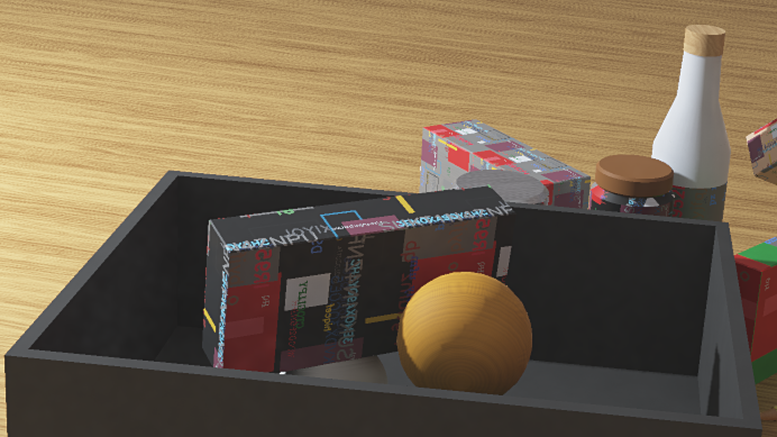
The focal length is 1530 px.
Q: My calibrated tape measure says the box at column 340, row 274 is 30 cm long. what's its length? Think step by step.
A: Physical size = 30.0 cm (your figure)
No estimate is needed, so the answer is 30.0 cm.
